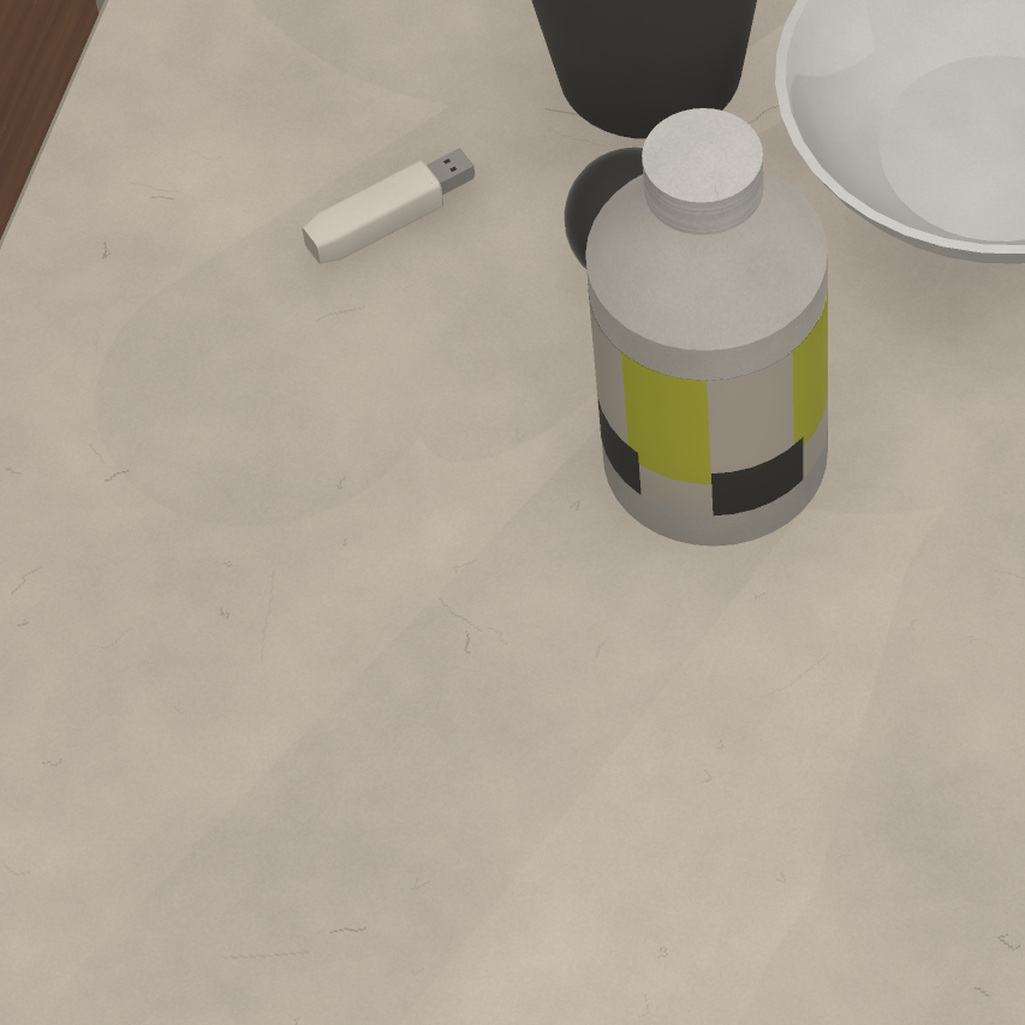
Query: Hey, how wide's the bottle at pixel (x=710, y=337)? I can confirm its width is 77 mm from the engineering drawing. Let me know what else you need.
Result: For the bottle at pixel (x=710, y=337), the width is 77 mm.
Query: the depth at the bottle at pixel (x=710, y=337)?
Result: The distance from the camera to the bottle at pixel (x=710, y=337) is 1203 mm.
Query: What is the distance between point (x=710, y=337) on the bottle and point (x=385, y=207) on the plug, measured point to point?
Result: The segment joining point (x=710, y=337) on the bottle and point (x=385, y=207) on the plug has a length of 209 mm.
